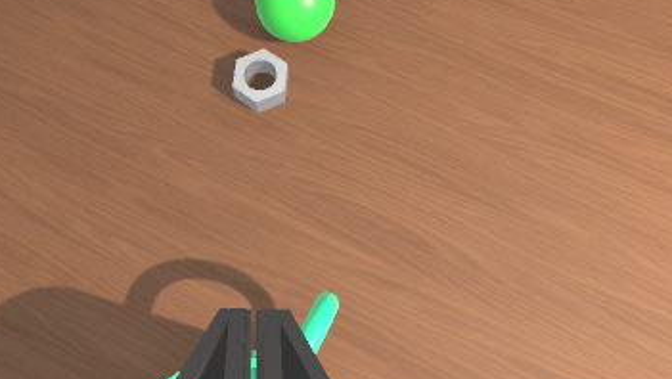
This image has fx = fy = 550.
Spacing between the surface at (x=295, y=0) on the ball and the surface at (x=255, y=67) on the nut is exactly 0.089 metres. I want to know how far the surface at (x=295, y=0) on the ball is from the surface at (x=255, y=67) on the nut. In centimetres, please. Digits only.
8.9

